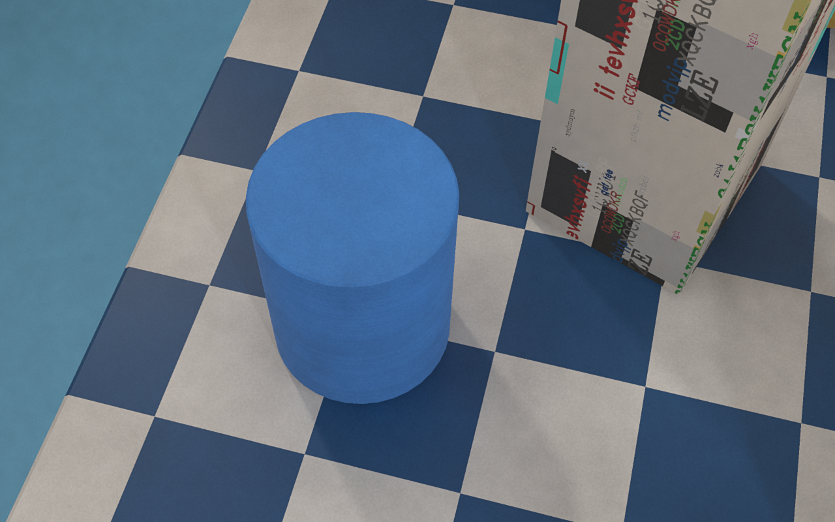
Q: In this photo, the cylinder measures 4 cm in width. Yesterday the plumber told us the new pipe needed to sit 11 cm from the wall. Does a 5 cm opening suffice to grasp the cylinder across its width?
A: Yes.
